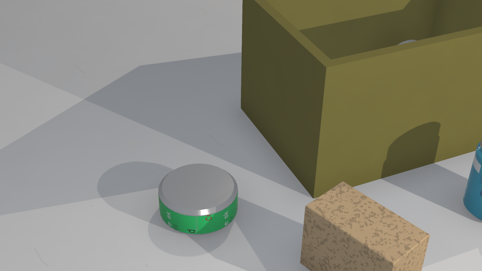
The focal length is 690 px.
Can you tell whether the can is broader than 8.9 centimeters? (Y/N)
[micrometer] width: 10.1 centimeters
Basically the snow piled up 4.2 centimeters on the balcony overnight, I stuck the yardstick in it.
Y.
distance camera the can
87.9 centimeters.
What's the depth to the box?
75.5 centimeters.
